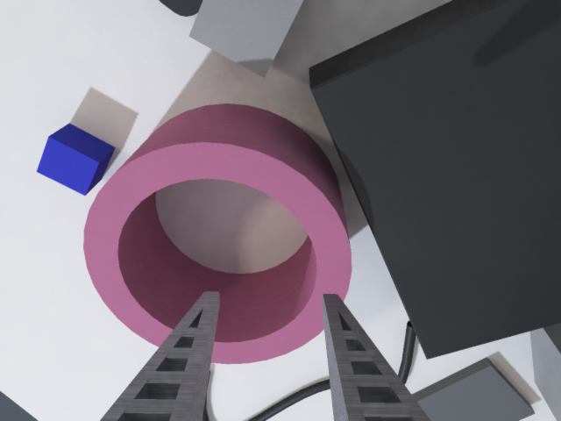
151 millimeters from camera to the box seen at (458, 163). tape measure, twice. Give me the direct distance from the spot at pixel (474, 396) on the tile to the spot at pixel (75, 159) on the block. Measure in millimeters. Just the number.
248
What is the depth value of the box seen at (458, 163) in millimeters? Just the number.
151
